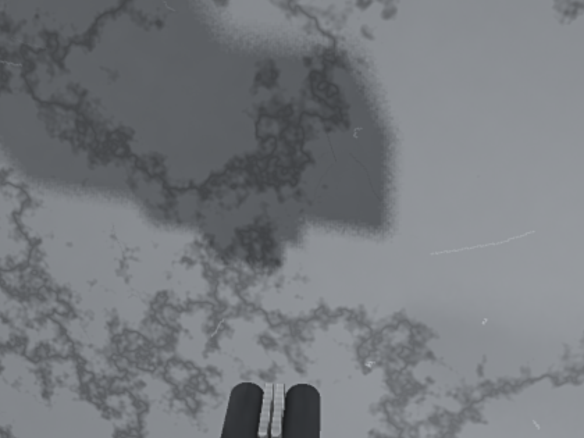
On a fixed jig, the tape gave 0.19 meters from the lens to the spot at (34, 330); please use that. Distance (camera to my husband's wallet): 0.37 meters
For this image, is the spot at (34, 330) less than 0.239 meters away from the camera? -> Yep.
